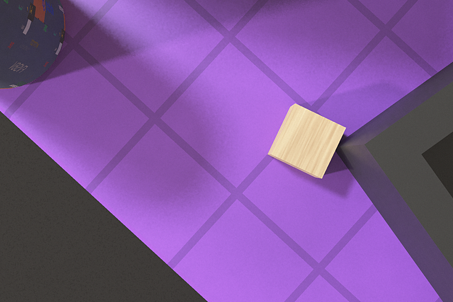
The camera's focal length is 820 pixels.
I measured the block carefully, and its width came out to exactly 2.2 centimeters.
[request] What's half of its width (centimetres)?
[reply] 1.1cm
